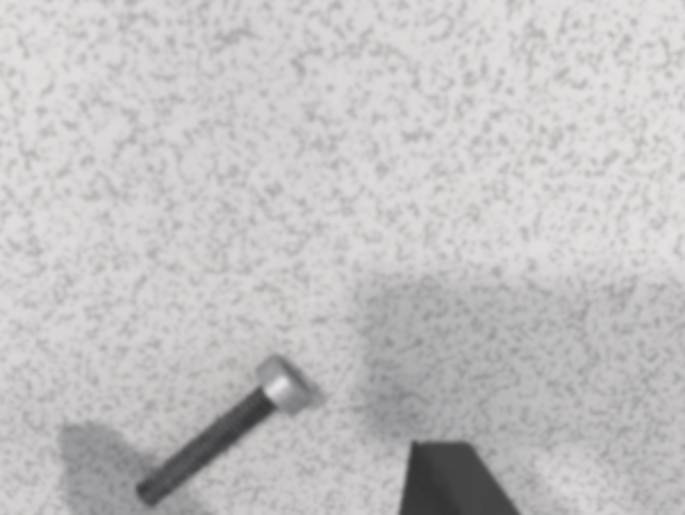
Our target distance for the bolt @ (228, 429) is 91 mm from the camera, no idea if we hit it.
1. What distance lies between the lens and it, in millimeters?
103 mm
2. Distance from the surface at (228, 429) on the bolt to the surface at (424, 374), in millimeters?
40 mm
